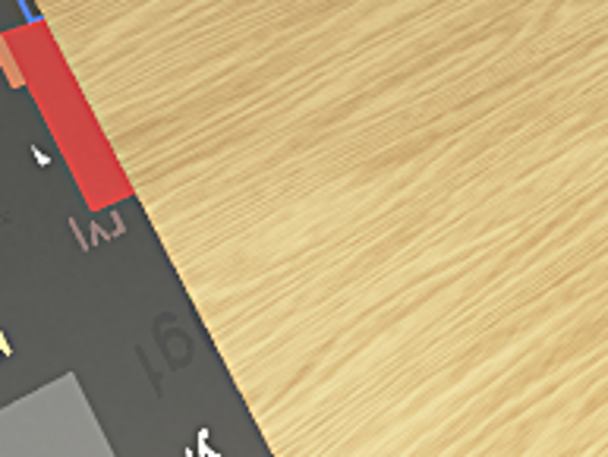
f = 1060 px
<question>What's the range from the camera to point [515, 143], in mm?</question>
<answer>Somewhere near 620 millimetres.</answer>
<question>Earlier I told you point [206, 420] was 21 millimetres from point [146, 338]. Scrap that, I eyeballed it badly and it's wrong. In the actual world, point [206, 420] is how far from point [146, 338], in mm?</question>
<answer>It comes to 43 millimetres.</answer>
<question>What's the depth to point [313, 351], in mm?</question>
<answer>513 millimetres or so.</answer>
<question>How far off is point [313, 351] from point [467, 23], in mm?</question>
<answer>The distance is about 225 millimetres.</answer>
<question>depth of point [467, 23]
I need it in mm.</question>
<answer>Point [467, 23] sits about 630 millimetres away.</answer>
